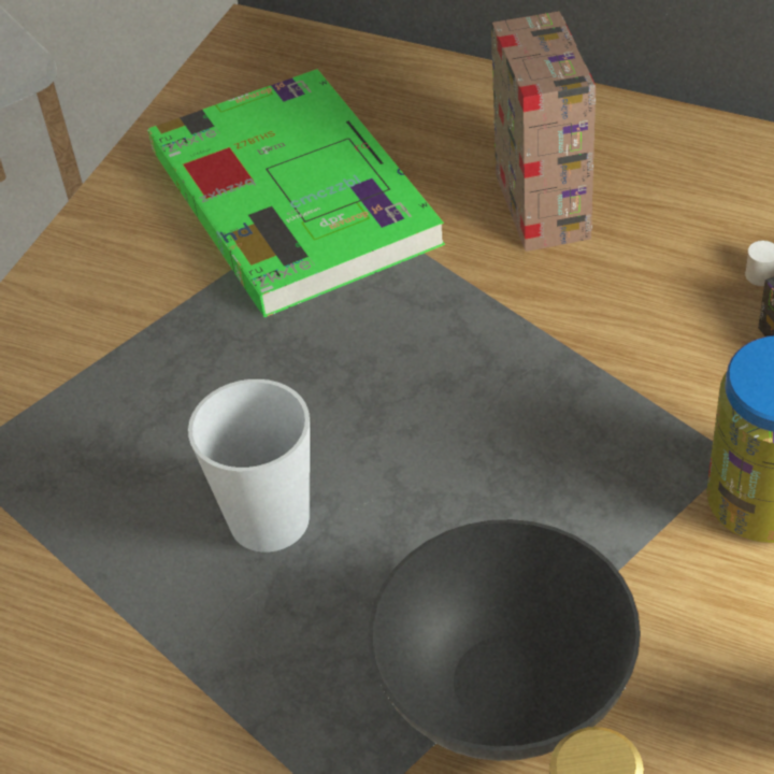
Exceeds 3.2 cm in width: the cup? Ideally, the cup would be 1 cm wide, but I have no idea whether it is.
yes

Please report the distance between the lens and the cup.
approximately 115.8 cm

